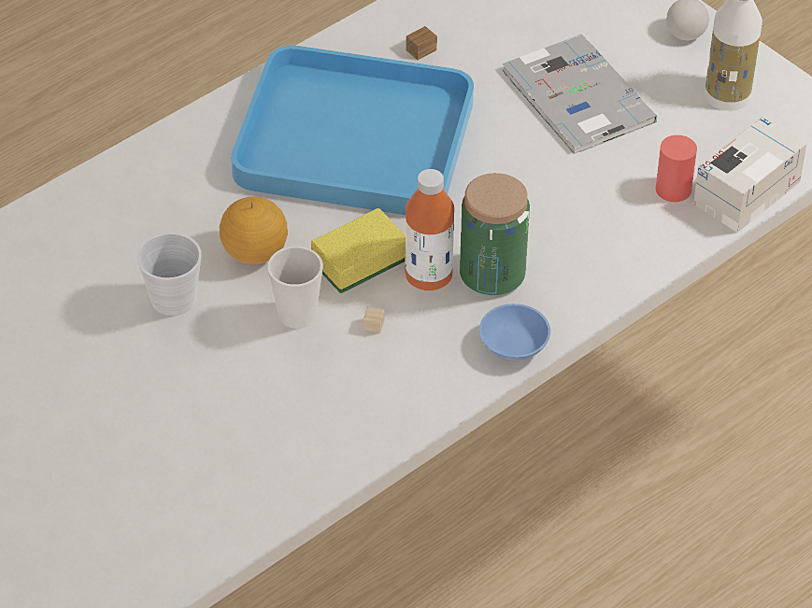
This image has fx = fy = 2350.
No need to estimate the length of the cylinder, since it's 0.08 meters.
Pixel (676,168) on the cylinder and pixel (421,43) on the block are 0.39 meters apart.
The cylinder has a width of 0.04 meters.
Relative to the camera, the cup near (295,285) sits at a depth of 2.6 meters.
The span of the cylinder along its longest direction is 0.08 meters.
